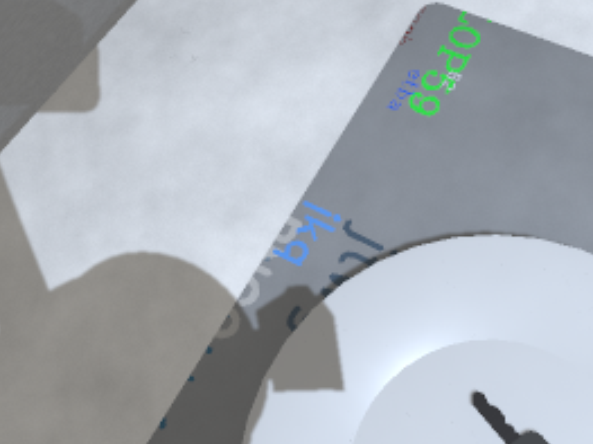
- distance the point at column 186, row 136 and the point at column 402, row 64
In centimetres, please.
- 12.7 cm
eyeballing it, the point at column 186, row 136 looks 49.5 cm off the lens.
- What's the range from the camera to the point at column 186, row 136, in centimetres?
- 50.3 cm
